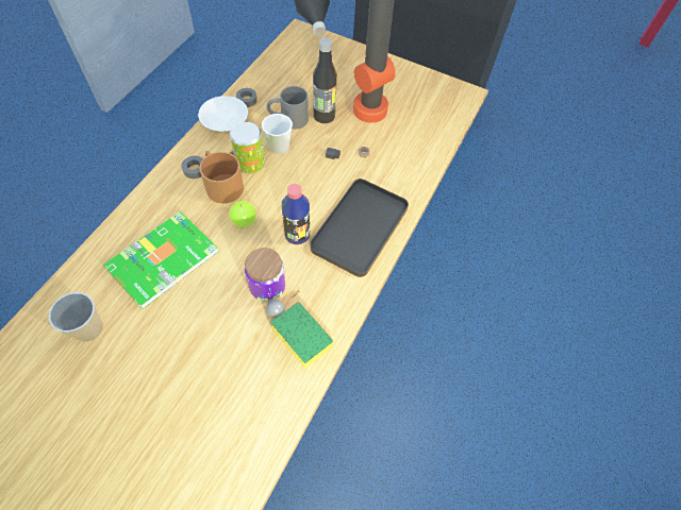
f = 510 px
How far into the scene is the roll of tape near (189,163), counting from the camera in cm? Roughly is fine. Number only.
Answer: 127
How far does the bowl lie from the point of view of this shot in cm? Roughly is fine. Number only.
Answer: 137
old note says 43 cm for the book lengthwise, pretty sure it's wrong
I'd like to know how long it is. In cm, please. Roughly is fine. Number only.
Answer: 20
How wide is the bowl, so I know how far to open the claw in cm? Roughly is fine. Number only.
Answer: 12
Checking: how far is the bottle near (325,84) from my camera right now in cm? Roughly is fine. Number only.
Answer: 126
